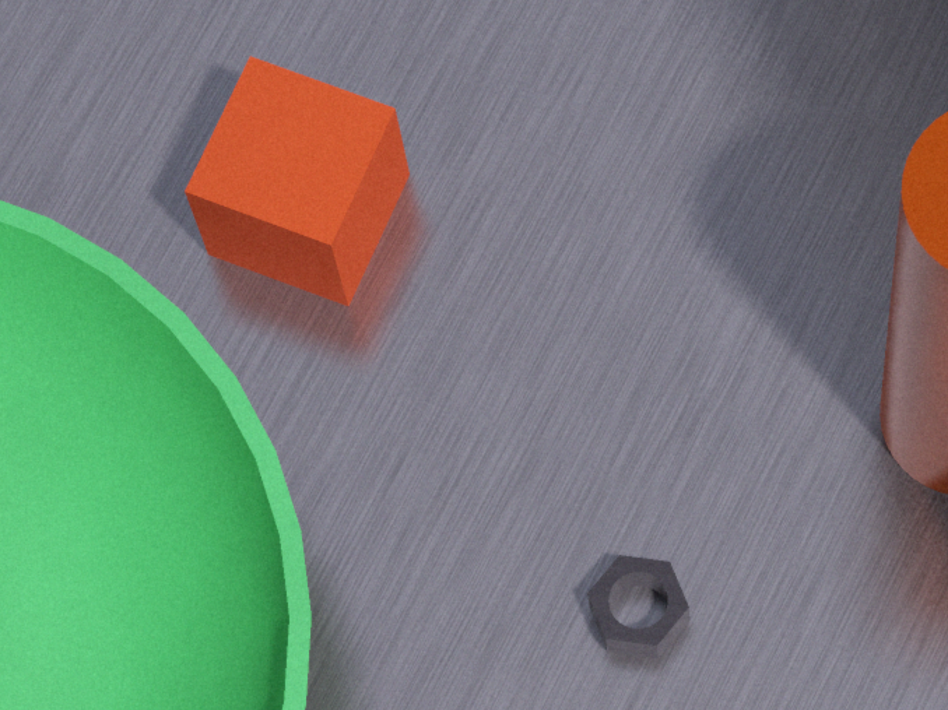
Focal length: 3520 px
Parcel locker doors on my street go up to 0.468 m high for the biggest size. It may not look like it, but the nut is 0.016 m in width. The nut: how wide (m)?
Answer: 0.016 m
